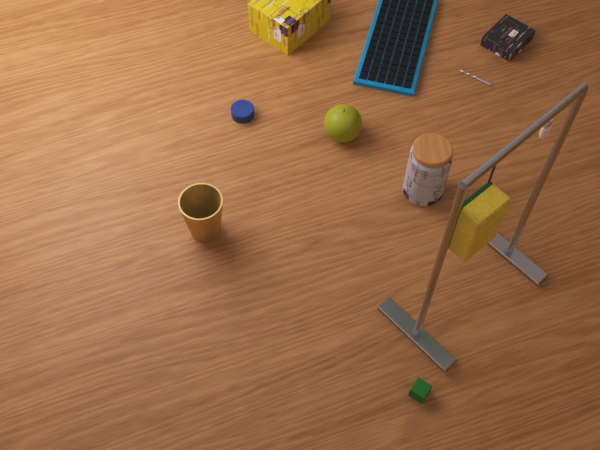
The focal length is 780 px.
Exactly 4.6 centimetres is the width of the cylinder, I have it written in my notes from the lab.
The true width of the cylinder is 4.6 centimetres.
